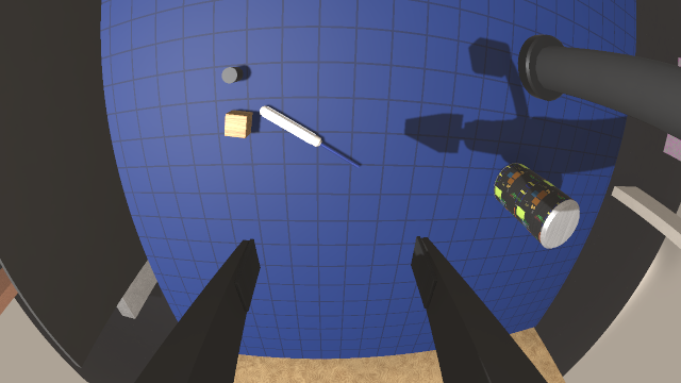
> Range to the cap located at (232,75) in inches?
About 10in from the camera.
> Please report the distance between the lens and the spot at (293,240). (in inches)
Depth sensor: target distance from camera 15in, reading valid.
15in from the camera.
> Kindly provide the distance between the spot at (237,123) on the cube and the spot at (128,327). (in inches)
103in
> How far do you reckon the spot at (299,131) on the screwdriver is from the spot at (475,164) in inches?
9in
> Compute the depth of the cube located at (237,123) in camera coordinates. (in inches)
11in from the camera.
